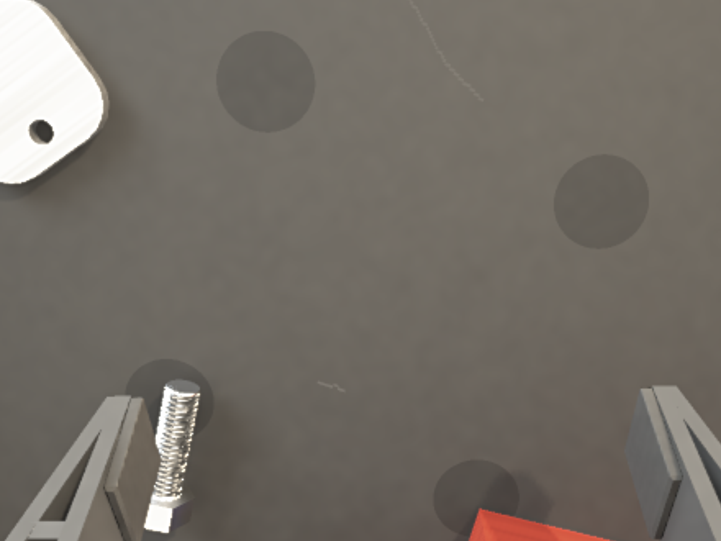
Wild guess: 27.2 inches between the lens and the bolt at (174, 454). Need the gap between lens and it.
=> 5.5 inches.
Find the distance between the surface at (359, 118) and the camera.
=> 5.2 inches.
